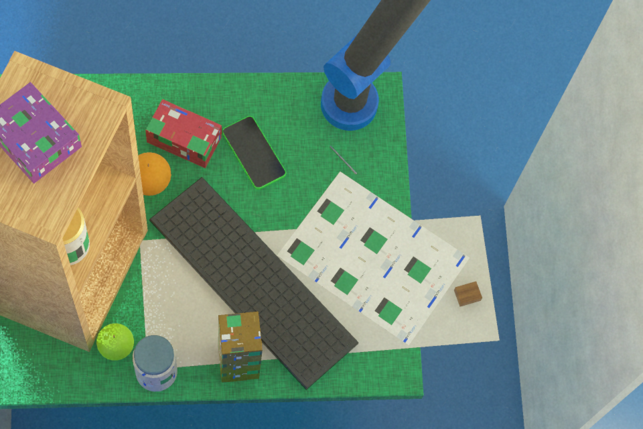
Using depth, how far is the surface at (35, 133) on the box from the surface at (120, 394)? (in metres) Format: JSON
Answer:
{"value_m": 0.67}
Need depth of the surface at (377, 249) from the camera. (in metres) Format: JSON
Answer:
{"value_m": 2.68}
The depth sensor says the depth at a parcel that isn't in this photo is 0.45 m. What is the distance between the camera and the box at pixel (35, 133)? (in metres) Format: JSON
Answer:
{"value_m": 2.04}
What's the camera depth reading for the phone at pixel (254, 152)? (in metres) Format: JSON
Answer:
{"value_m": 2.72}
